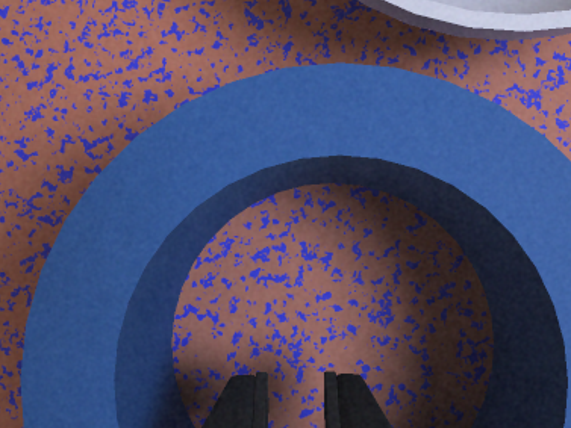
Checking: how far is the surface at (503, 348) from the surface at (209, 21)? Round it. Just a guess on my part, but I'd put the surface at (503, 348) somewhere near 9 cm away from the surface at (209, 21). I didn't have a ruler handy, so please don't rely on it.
10 cm.
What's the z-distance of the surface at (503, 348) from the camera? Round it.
15 cm.
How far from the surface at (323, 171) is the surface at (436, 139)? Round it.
3 cm.
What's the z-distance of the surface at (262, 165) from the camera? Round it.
12 cm.
